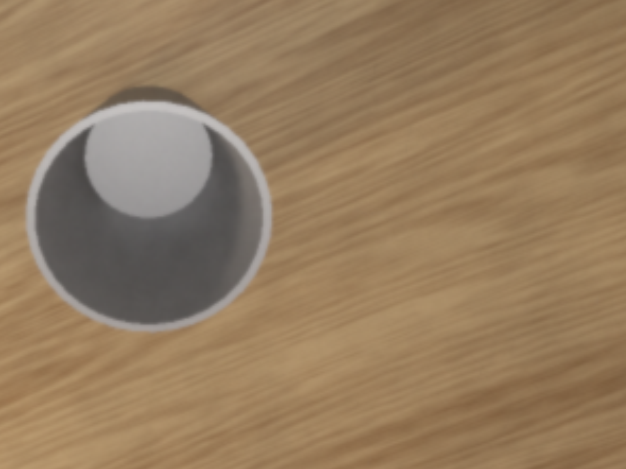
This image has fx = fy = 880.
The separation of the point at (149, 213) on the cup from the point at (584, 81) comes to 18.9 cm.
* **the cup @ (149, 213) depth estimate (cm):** 38.4
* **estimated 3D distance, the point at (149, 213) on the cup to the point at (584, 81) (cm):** 18.9
